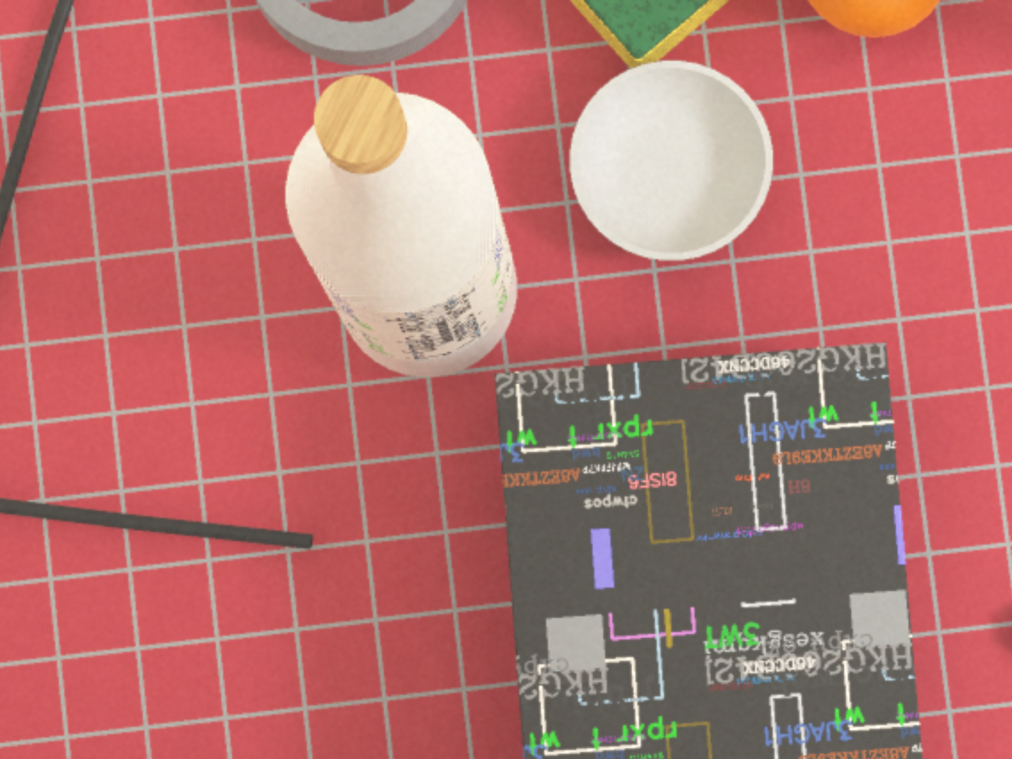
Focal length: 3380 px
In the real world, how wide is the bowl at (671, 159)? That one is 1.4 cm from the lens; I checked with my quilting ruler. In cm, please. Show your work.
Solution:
1.4 cm can't be right, so I'll go by the picture.
Distance ≈ 141.5 cm
Opposite edges: (570, 160), (771, 160)
Apparent span = 771 − 570 = 201 px
Real span = distance × apparent span / focal length = 141.5 × 201 / 3380 = 8.4 cm
